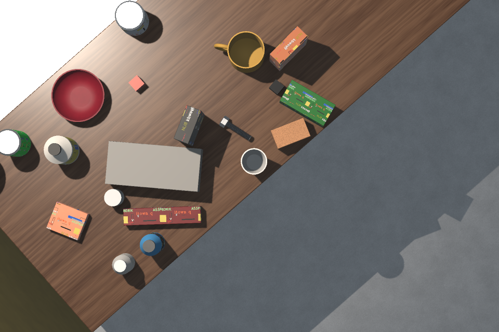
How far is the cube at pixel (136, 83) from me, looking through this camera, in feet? 9.2 feet
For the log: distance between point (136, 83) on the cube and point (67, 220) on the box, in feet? 1.3 feet
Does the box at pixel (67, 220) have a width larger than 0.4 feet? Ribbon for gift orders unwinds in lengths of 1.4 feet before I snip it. no
